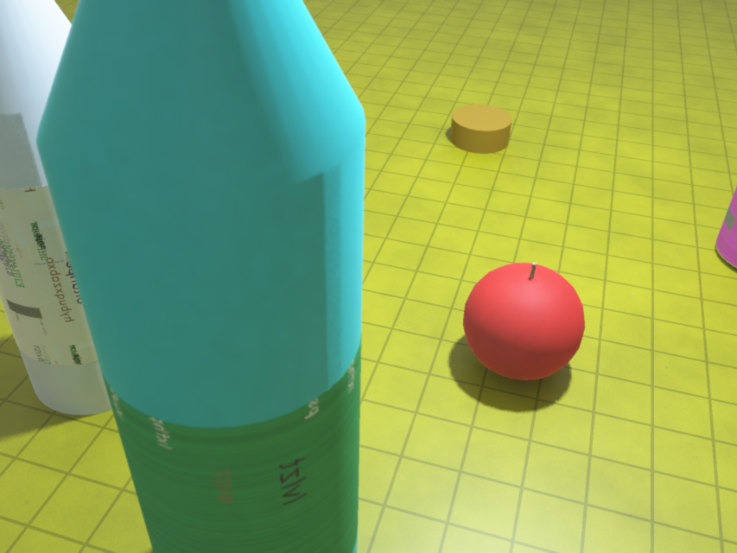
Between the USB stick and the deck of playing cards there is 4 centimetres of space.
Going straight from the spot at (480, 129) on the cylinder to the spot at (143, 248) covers 53 centimetres.
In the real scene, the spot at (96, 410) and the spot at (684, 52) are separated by 80 centimetres, point to point.
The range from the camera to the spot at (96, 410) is 42 centimetres.
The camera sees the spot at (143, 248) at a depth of 18 centimetres.
